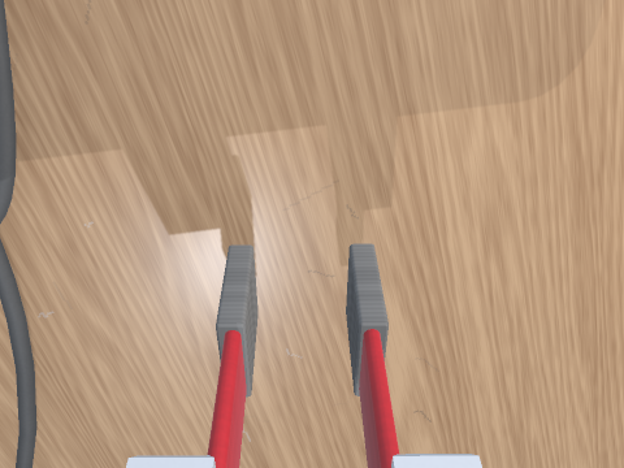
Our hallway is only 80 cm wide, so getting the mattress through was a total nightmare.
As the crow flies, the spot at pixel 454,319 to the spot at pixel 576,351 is 4.9 cm.
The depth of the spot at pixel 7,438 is 17.4 cm.
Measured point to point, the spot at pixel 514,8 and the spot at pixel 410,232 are 6.4 cm apart.
